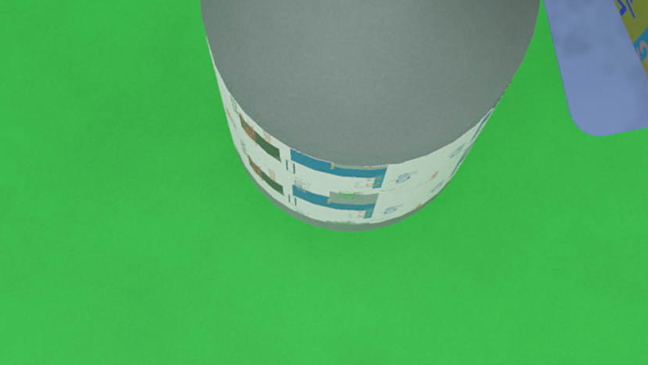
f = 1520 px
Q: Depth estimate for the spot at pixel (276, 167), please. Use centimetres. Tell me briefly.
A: 34.6 cm from the camera.
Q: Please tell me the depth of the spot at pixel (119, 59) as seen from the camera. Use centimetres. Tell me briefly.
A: Roughly 41.9 cm from the viewpoint.
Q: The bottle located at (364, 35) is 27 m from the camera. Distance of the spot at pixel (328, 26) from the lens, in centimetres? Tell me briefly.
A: Looks like 26.7 cm.
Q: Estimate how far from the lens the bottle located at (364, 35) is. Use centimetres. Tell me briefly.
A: It looks closer to 26.6 cm, so I'd double-check that 27 m.
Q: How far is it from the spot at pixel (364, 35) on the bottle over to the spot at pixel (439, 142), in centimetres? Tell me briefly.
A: That's roughly 4 cm.
